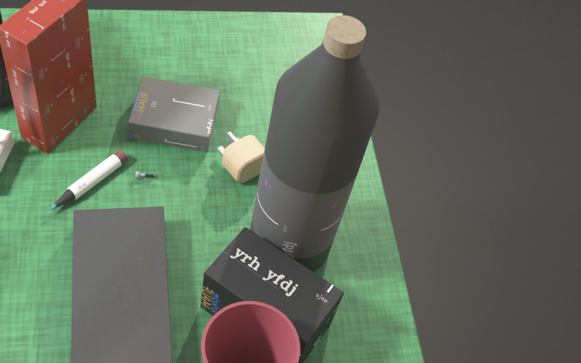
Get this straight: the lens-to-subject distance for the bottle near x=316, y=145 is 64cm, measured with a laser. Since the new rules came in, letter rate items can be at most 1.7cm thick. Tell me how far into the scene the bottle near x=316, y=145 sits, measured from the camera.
64cm
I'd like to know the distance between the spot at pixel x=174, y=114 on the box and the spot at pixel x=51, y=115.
13.3cm
